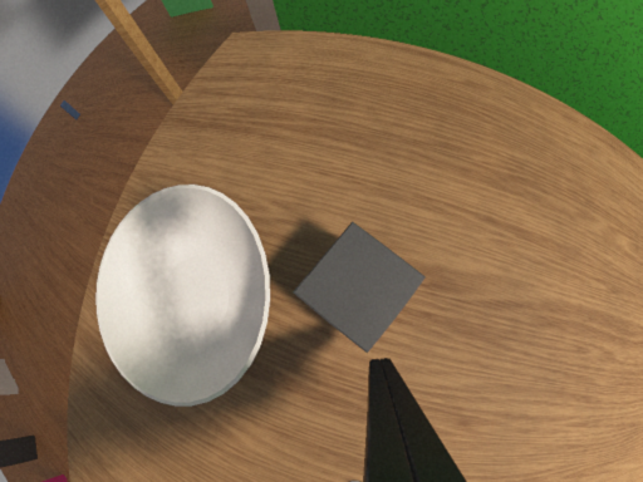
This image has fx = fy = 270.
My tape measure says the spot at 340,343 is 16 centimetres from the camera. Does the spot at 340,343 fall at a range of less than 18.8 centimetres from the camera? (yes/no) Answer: Yes
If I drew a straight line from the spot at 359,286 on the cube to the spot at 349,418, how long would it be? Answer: 9.4 centimetres
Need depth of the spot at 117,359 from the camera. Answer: 13.3 centimetres
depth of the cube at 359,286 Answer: 12.4 centimetres
